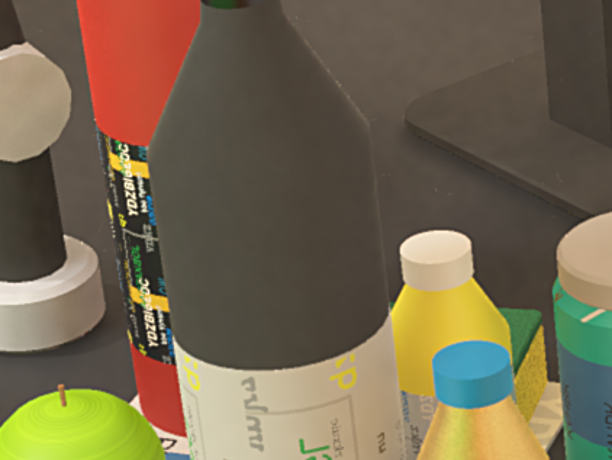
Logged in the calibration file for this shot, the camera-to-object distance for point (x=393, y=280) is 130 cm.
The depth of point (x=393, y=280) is 130 cm.
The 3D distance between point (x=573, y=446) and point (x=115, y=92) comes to 22 cm.
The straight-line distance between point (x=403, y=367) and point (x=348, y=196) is 12.4 cm.
